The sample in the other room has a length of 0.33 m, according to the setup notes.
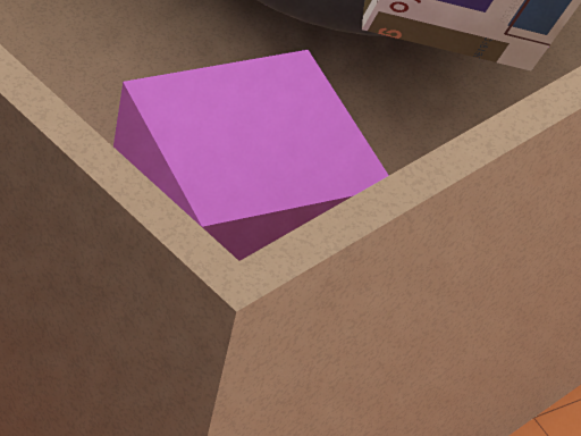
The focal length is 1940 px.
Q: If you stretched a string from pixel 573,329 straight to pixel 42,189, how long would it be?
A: 0.15 m.
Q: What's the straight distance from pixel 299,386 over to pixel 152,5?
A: 0.22 m.
